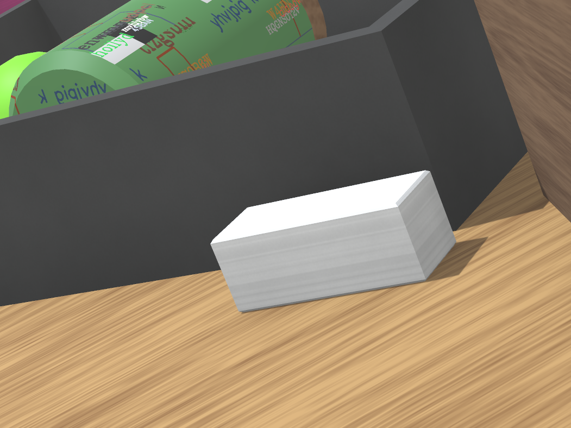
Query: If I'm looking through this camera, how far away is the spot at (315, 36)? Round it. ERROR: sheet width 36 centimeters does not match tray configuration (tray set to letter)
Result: Close to 82 centimeters.
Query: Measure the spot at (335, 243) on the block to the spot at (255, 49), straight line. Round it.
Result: The distance is about 22 centimeters.
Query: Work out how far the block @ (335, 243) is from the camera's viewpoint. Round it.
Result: 58 centimeters or so.
